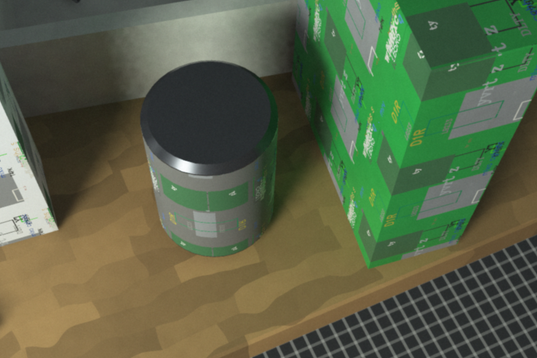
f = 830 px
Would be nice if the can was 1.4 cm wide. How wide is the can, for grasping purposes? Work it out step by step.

Depth: about 44.9 cm
Edges: (147, 158), (275, 158)
Apparent span = 275 - 147 = 128 px
Physical span = depth * apparent span / focal length = 44.9 * 128 / 830 = 6.9 cm
